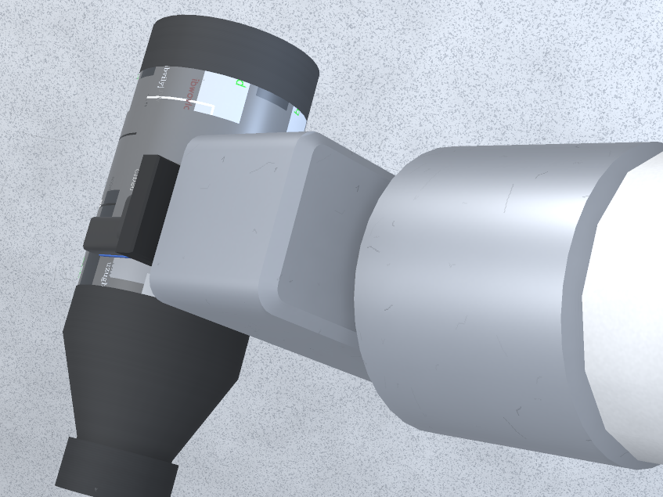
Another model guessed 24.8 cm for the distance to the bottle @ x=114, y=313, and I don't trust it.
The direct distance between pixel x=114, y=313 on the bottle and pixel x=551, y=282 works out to 13.5 cm.
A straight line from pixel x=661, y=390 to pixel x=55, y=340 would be 83.3 cm long.
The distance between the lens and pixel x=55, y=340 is 100.4 cm.
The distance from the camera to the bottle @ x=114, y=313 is 32.6 cm.
